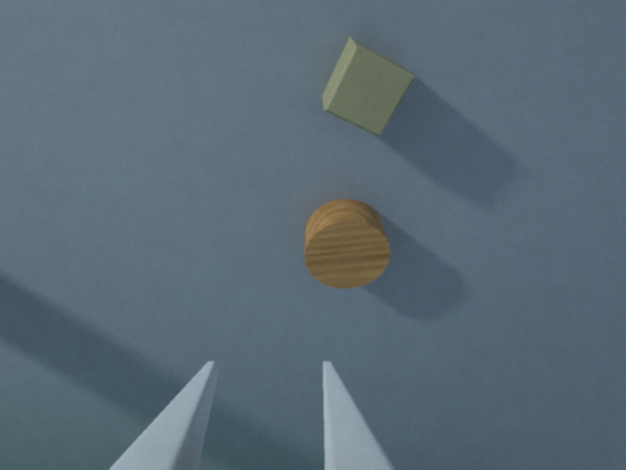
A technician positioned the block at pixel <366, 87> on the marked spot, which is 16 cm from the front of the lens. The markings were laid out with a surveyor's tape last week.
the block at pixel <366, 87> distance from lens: 16 cm
